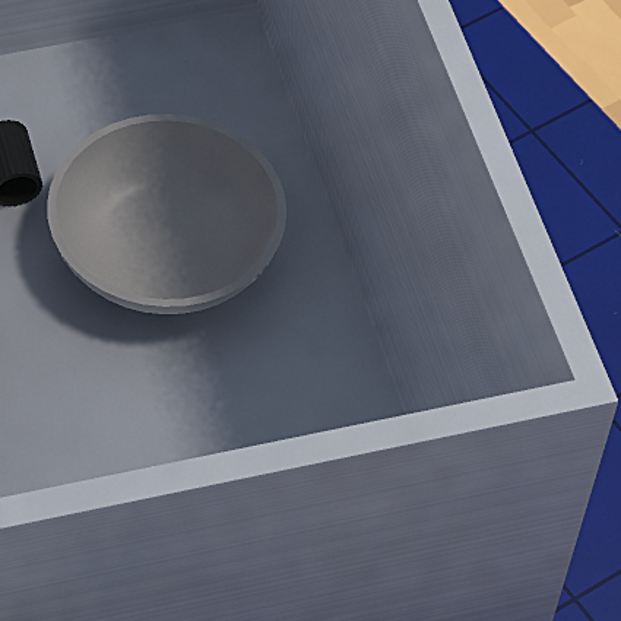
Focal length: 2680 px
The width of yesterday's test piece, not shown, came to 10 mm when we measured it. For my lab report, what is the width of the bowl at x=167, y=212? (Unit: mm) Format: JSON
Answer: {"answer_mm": 82}
